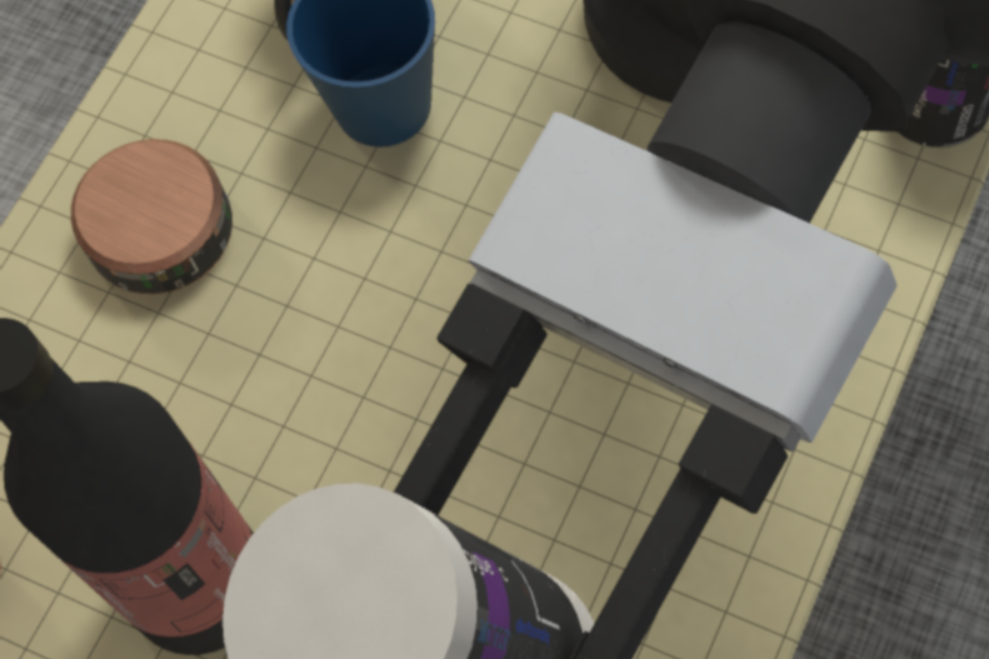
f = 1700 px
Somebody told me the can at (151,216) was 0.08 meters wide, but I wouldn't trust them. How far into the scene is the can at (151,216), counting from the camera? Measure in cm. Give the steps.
Real size: about 8.2 cm
Edges: (84, 250), (219, 182)
Apparent size = sqrt((219 - 84)^2 + (250 - 182)^2) = 151 px
Distance = focal length * real size / apparent size = 1700 * 8.2 / 151 = 92.3 cm
